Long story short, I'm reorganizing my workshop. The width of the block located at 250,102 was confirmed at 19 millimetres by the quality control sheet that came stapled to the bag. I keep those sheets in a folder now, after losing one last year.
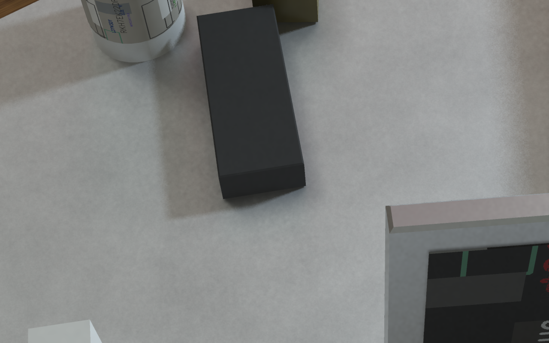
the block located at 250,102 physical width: 19 millimetres
